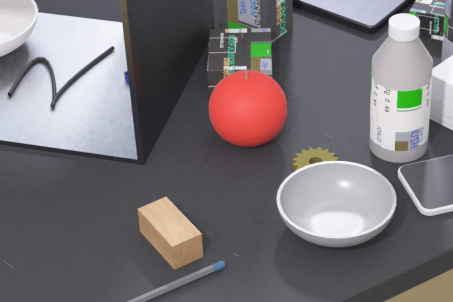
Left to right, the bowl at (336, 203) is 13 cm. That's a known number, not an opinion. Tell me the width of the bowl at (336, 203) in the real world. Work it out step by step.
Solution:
Real size: about 13.0 cm (your figure)
So the width is 13.0 cm.
